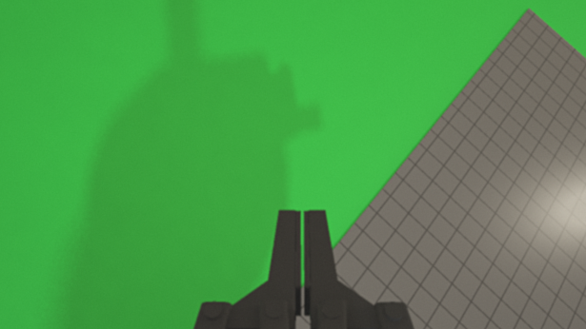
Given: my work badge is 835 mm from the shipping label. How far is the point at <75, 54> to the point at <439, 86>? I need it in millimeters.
240 mm.
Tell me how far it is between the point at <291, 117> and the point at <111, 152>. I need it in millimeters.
106 mm.
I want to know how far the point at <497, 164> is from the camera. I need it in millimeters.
290 mm.
